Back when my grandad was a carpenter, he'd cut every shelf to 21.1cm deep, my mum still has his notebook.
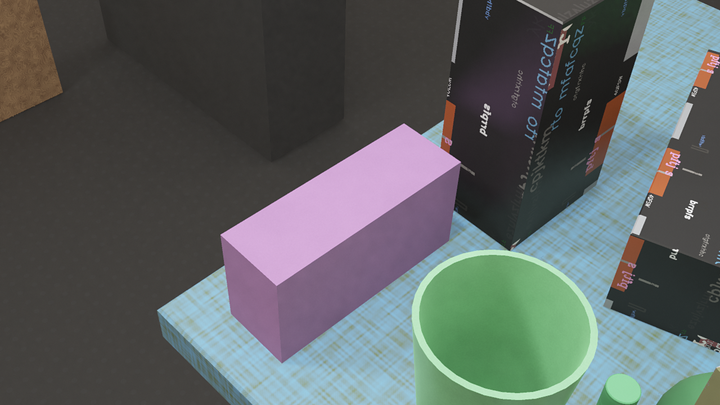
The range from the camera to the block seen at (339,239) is 43.8cm.
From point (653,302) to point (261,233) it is 22.5cm.
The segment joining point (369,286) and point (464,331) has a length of 9.6cm.
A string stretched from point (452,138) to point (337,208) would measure 10.1cm.
